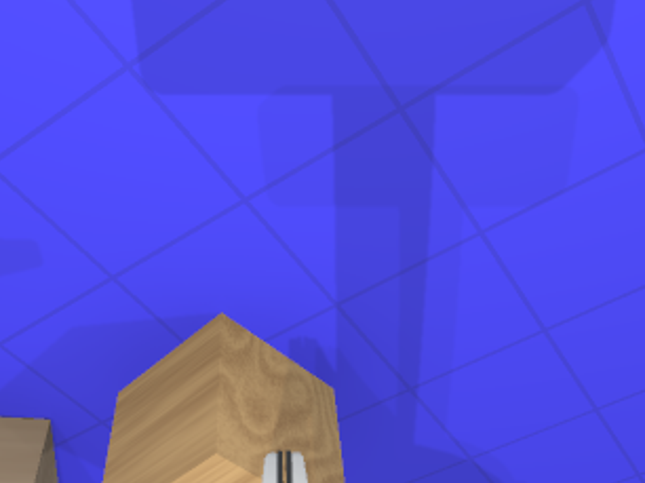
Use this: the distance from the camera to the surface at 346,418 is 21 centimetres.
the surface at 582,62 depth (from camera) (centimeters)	14.8
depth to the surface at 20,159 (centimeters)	15
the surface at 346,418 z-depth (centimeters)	21
